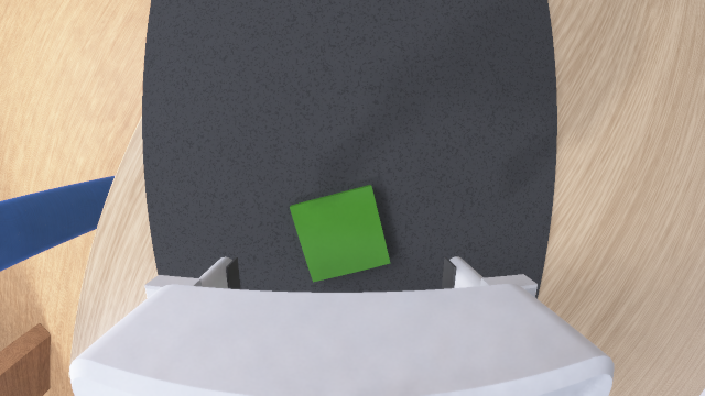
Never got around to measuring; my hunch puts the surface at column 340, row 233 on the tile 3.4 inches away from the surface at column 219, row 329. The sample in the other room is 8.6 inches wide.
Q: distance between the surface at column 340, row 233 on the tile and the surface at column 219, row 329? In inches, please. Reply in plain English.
The direct distance between the surface at column 340, row 233 on the tile and the surface at column 219, row 329 works out to 5.2 inches.
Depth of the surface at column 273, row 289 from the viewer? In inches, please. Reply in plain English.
The depth of the surface at column 273, row 289 is 8.3 inches.
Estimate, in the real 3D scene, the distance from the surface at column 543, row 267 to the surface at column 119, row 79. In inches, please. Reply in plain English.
The 3D distance between the surface at column 543, row 267 and the surface at column 119, row 79 comes to 48.1 inches.
